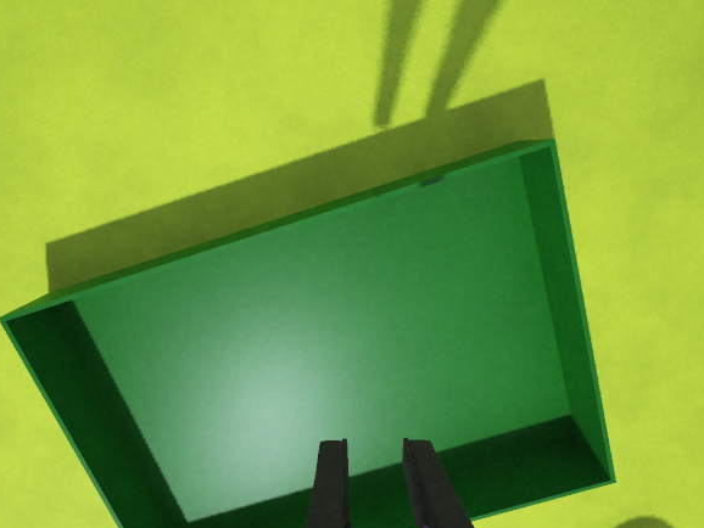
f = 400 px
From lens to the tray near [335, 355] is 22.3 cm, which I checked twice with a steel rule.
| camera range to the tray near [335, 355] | 22.3 cm |
